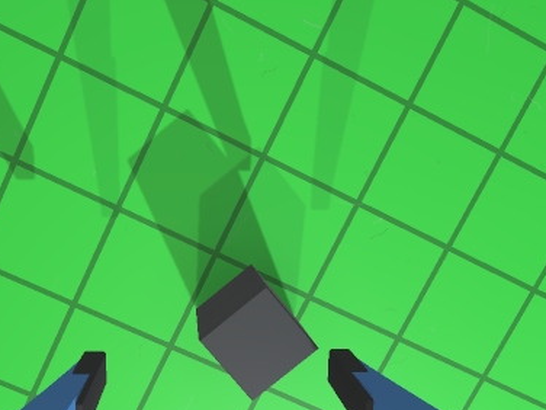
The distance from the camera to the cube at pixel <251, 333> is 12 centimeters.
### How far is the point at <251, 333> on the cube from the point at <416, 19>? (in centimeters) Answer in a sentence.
The segment joining the point at <251, 333> on the cube and the point at <416, 19> has a length of 12.5 centimeters.

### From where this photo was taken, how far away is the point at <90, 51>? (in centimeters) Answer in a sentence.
Measured from the camera, the point at <90, 51> is 12.5 centimeters away.

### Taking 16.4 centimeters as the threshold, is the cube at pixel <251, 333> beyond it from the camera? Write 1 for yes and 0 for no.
0

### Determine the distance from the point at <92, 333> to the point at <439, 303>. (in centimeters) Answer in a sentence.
From the point at <92, 333> to the point at <439, 303> it is 13.6 centimeters.

